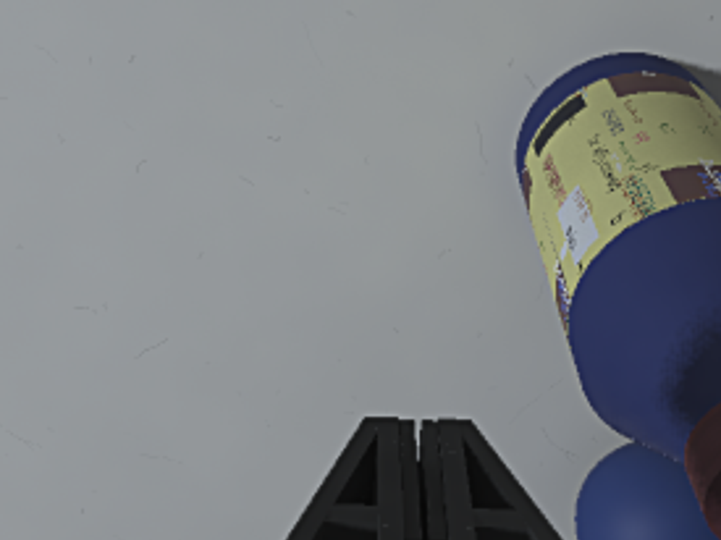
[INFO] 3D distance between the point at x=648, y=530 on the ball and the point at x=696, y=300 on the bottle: 0.14 m.
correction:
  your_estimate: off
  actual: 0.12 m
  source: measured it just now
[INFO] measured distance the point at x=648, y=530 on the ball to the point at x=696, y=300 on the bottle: 0.12 m.
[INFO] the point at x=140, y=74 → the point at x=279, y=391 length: 0.1 m.
